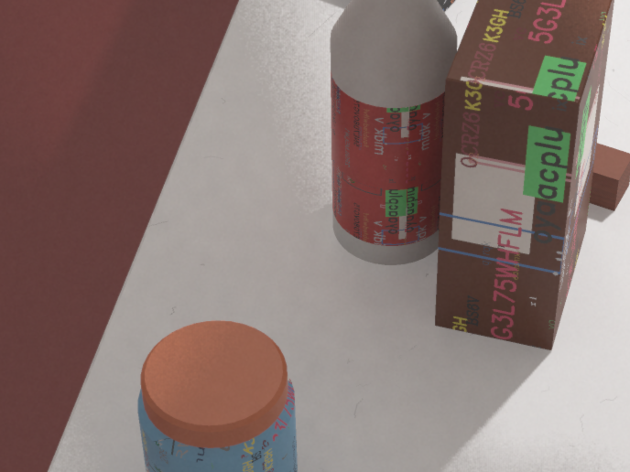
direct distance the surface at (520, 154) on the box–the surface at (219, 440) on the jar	20 cm
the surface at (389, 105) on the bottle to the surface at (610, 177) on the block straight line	16 cm
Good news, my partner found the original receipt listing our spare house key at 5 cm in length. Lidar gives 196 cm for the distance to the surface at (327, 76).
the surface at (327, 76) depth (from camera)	196 cm
